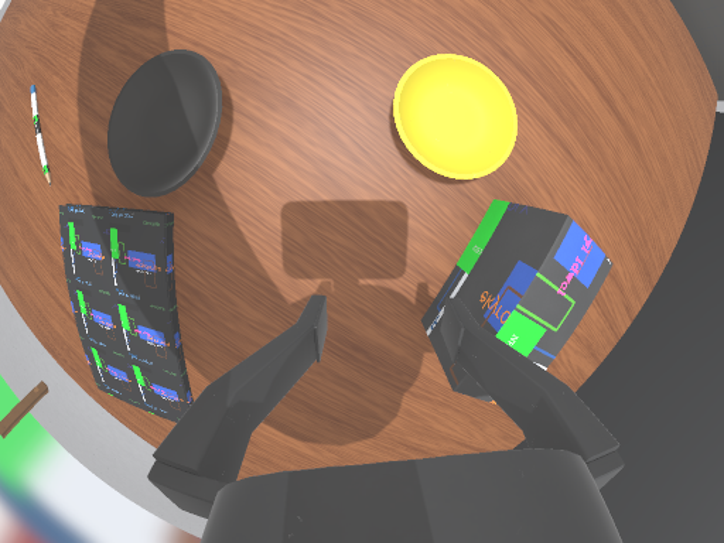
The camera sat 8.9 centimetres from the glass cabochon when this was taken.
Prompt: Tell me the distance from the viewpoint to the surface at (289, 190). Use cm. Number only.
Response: 16.9

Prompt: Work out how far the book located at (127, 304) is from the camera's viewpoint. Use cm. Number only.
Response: 17.9

